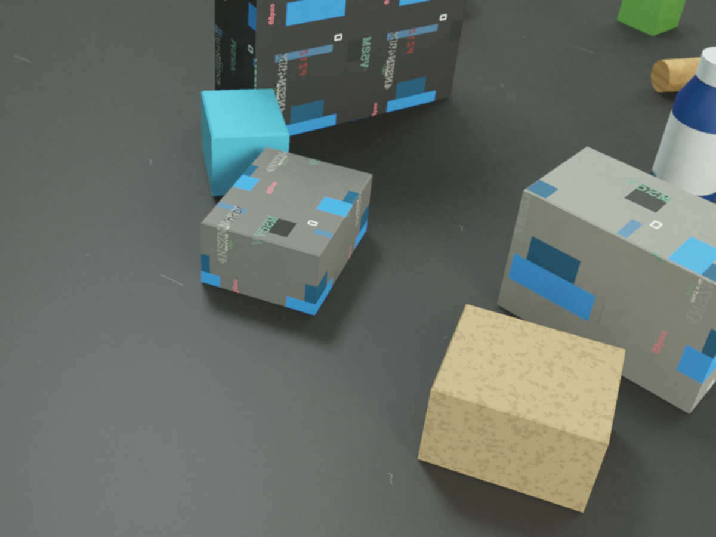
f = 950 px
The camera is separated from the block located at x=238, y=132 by 56 centimeters.
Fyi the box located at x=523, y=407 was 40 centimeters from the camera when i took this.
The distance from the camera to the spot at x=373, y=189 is 61 centimeters.
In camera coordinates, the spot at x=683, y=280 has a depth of 44 centimeters.
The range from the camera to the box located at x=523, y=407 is 40 centimeters.
